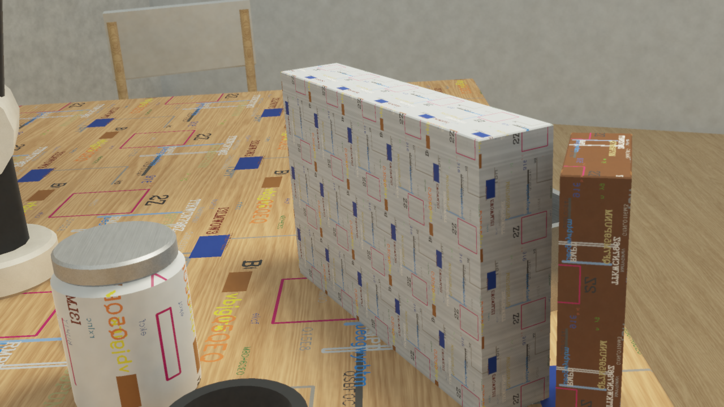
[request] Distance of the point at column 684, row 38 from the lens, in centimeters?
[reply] Approx. 375.5 centimeters.
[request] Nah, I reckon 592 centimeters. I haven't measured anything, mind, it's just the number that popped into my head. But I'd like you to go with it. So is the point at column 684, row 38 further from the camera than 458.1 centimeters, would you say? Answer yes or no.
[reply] No.
